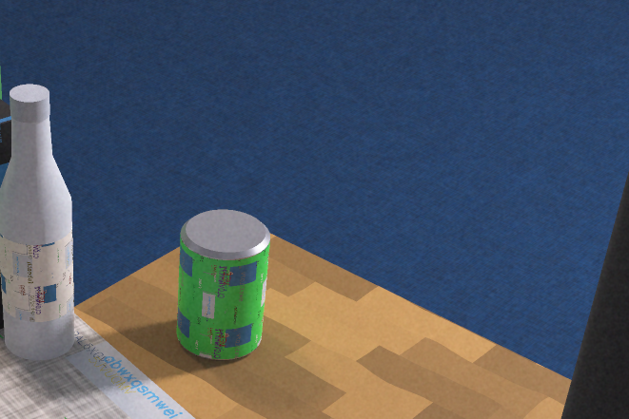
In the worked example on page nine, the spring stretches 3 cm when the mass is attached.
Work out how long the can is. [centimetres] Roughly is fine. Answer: Around 13 cm.
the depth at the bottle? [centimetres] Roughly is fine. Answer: Around 104 cm.
